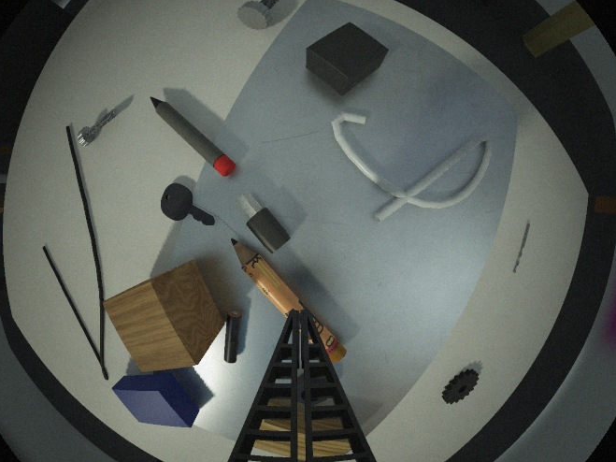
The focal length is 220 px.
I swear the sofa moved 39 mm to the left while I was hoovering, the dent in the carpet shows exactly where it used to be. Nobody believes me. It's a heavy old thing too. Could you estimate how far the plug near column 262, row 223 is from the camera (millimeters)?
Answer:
133 mm
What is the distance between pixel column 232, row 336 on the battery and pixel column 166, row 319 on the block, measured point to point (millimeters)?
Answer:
59 mm
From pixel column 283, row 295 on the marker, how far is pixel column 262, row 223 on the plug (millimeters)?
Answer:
48 mm
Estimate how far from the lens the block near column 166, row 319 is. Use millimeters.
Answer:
96 mm
